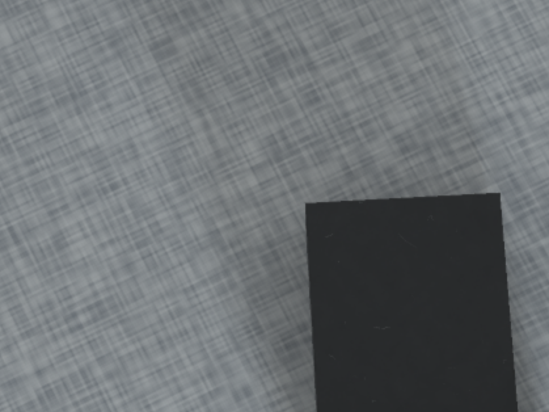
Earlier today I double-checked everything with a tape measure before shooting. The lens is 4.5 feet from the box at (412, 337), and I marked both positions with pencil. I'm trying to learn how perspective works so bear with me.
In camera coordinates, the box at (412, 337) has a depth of 4.5 feet.
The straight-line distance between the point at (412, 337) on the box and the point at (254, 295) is 0.3 feet.
